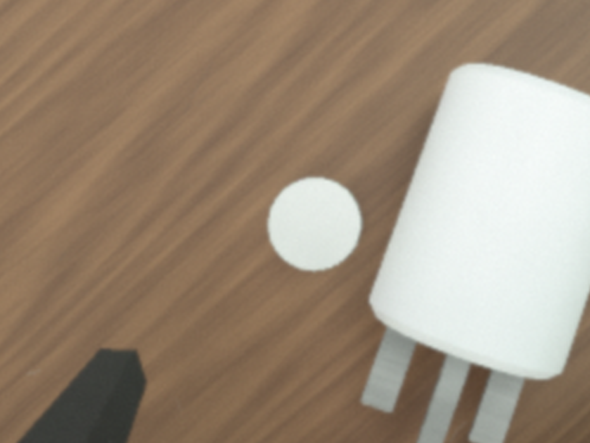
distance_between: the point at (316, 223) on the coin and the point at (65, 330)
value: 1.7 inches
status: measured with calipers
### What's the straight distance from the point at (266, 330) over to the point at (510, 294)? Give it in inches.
1.9

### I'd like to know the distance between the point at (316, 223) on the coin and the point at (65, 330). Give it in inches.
1.7

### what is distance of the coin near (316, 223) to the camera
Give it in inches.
5.4

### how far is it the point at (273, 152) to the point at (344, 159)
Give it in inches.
0.5

